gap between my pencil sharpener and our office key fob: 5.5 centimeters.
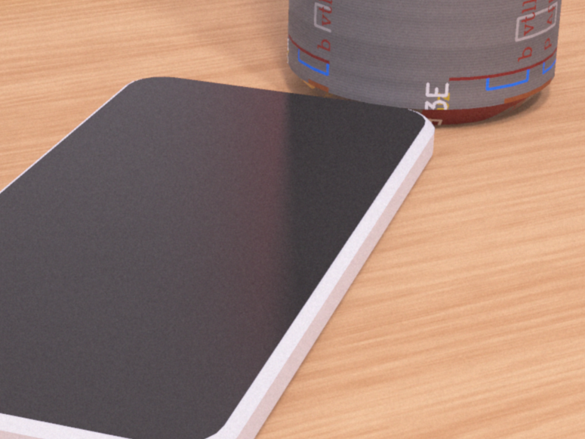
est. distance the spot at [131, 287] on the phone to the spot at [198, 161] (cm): 5.7
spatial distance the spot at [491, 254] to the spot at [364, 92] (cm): 6.8
